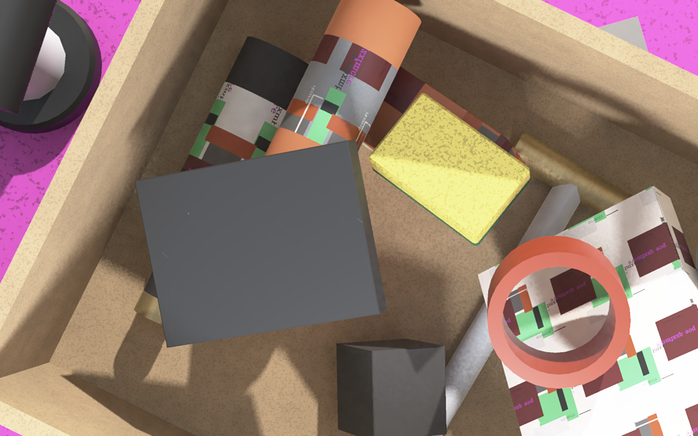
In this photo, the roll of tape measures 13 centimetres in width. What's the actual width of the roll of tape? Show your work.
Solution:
True span ≈ 13.0 cm (given)
So the width is 13.0 cm.
